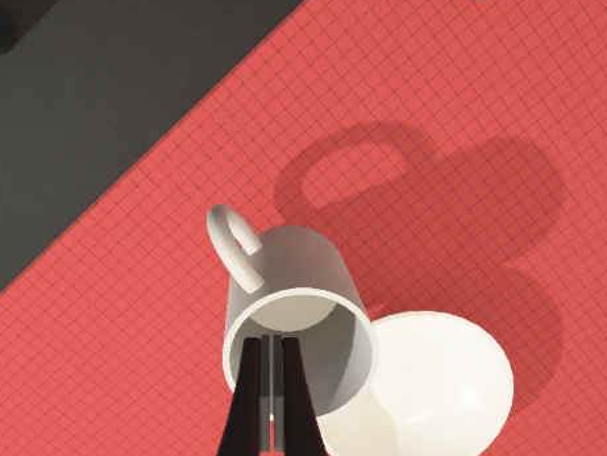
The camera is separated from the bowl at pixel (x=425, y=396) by 13.5 inches.
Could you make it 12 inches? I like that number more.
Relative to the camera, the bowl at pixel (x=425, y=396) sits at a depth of 13.5 inches.
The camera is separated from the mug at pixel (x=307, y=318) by 12.5 inches.
